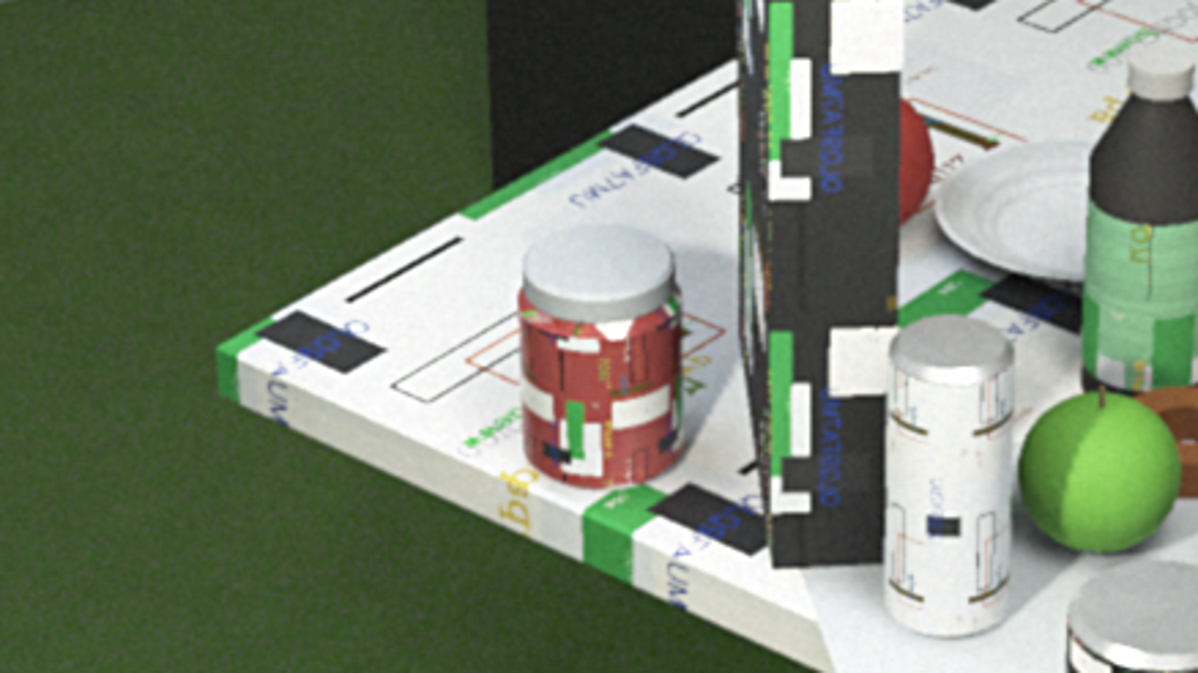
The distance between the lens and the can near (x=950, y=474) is 1.86 m.
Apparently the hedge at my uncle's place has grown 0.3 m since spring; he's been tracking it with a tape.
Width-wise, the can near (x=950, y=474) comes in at 0.05 m.
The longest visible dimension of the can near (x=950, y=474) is 0.14 m.
